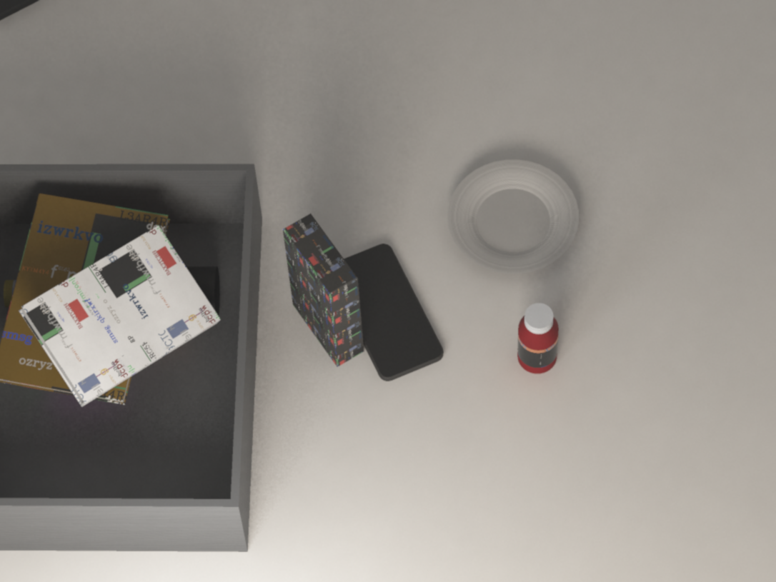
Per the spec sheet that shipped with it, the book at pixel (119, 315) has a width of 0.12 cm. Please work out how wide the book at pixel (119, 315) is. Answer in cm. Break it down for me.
0.12 cm can't be right, so I'll go by the picture.
Distance ≈ 280.5 cm
Opposite edges: (89, 266), (149, 364)
Size in pixels = √((149 - 89)² + (364 - 266)²) = 115 px
Focal length ≈ 2680 px
Actual size = distance · size in pixels / focal length = 280.5 · 115 / 2680 = 12.0 cm
